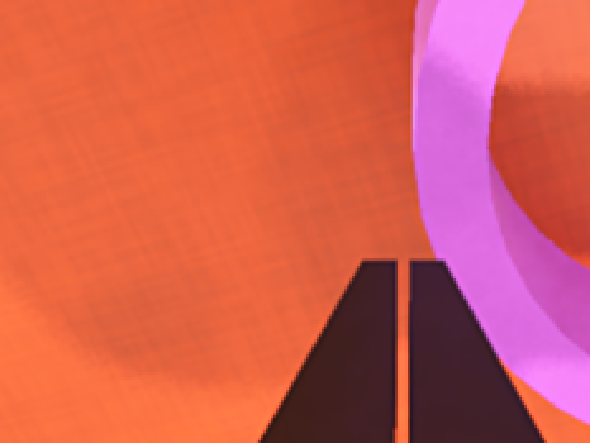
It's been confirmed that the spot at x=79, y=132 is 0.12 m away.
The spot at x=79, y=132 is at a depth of 0.12 m.
